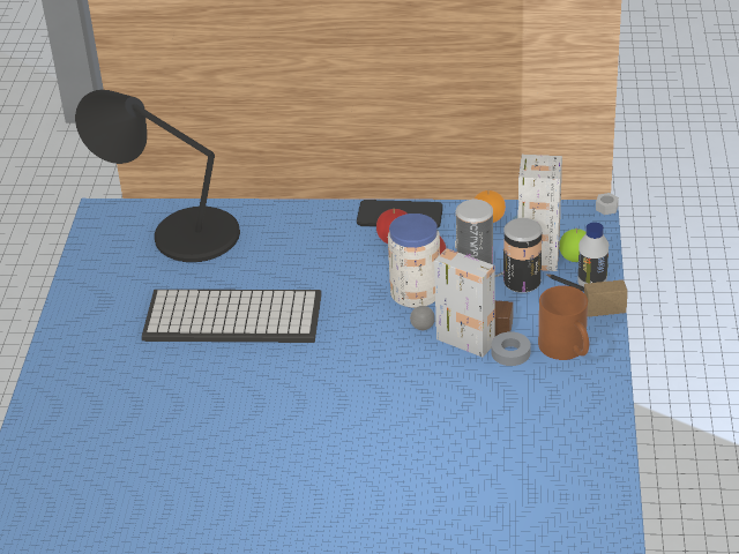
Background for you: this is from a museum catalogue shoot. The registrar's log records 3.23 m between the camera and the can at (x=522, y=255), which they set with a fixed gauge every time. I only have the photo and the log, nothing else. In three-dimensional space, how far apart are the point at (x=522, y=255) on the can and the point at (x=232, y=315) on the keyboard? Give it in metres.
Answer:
0.59 m
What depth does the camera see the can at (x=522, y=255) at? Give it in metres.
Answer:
3.23 m
